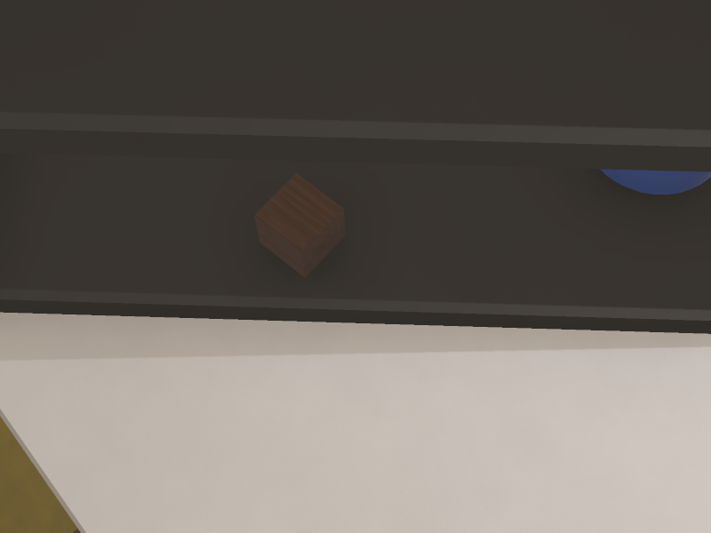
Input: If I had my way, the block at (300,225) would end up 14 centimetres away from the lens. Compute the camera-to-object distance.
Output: 46.9 centimetres.
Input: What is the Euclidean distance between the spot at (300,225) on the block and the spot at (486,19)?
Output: 14.1 centimetres.
